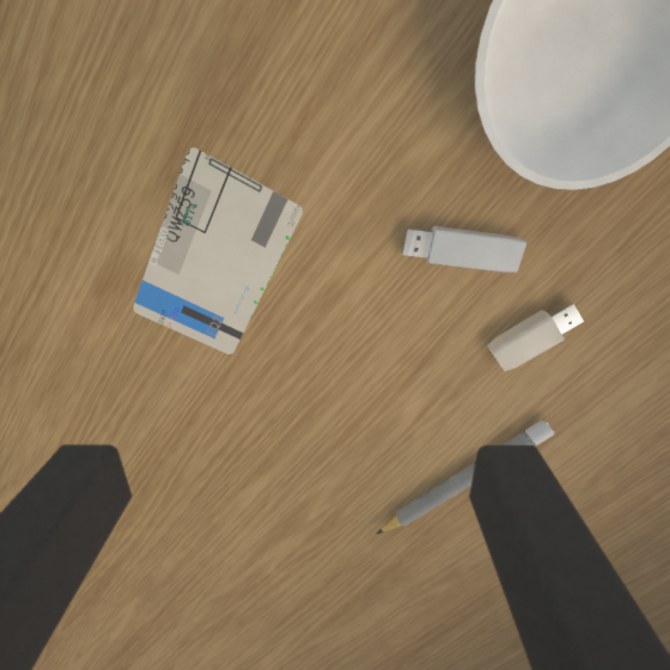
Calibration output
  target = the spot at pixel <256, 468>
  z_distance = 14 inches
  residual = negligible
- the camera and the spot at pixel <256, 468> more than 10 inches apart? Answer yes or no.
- yes
